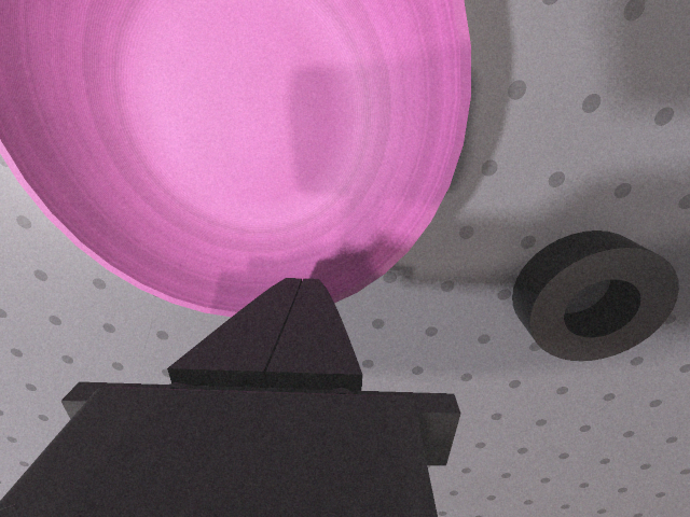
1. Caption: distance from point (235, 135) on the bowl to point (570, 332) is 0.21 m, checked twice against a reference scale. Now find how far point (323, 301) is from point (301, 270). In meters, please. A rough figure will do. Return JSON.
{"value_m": 0.04}
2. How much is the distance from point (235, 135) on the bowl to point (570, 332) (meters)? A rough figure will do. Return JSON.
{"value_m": 0.21}
